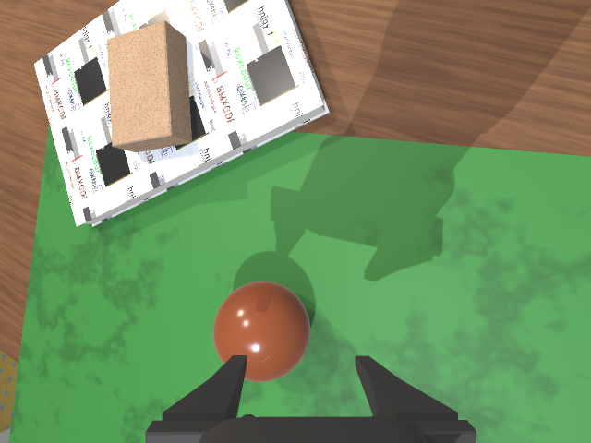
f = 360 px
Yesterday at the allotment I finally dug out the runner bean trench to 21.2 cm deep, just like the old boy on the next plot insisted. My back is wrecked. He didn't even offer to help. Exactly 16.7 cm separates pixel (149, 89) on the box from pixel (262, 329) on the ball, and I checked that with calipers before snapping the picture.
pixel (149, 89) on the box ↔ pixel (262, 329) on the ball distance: 16.7 cm
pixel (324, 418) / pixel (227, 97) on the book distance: 20.4 cm
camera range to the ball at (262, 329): 18.5 cm
